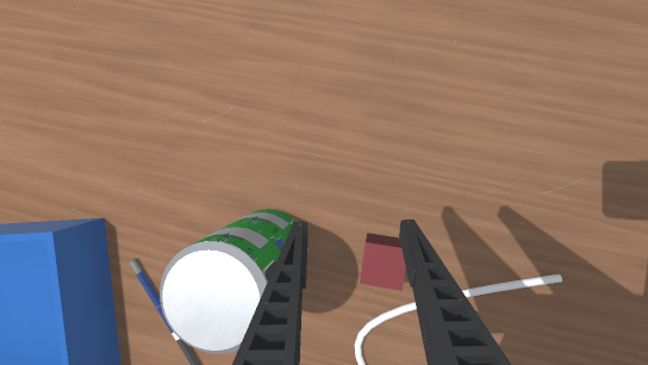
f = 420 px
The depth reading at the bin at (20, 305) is 0.4 meters.
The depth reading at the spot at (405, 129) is 0.333 meters.
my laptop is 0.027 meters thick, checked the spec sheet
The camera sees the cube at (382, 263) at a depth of 0.314 meters.
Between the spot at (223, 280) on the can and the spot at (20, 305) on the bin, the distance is 0.284 meters.
